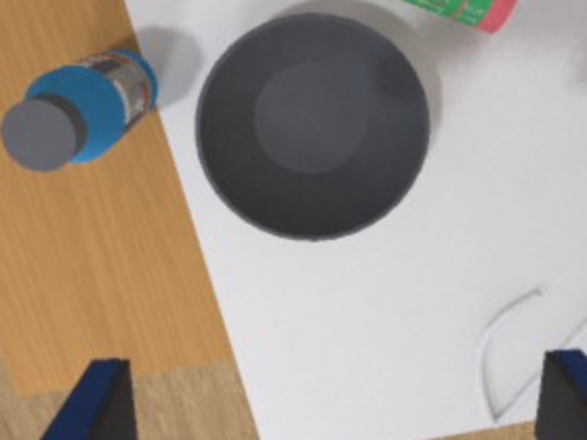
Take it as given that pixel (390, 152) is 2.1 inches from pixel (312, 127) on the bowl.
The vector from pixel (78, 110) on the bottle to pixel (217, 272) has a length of 7.4 inches.
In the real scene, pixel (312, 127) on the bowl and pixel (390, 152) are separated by 2.1 inches, point to point.
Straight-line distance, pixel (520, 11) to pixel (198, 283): 11.3 inches.
